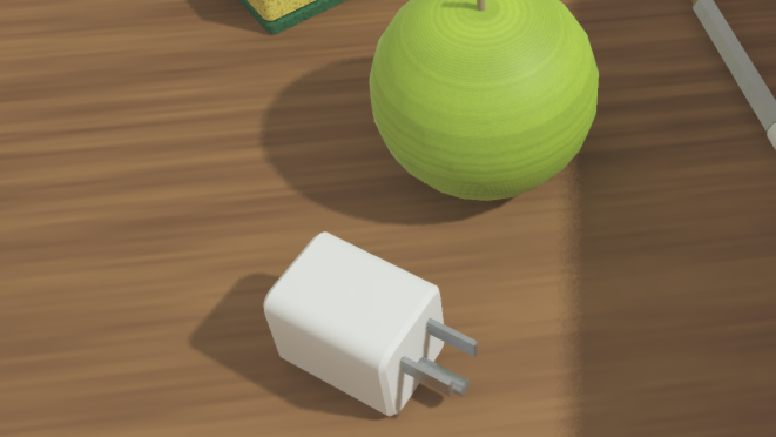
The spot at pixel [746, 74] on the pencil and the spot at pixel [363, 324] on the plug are 166 mm apart.
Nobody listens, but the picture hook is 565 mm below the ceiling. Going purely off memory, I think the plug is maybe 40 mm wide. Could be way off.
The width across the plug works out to 37 mm.
